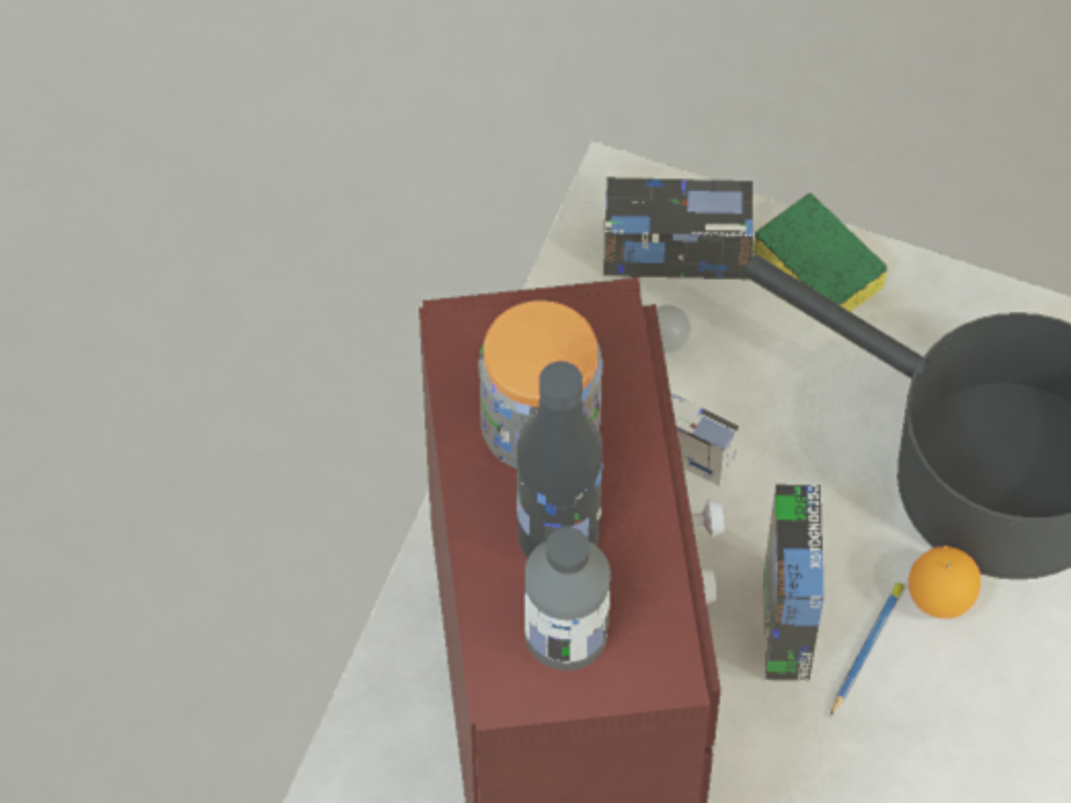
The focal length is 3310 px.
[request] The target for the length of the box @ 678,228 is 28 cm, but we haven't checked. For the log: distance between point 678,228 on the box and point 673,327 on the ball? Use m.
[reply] ~0.09 meters
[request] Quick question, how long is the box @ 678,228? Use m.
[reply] ~0.13 meters
